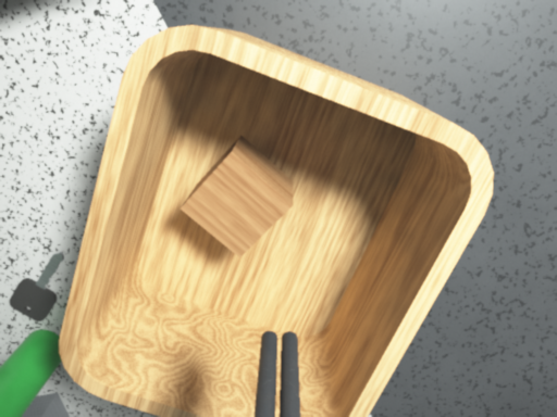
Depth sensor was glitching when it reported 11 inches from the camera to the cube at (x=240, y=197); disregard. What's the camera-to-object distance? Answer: about 8 inches
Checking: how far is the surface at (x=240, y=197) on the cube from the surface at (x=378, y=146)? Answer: about 3 inches
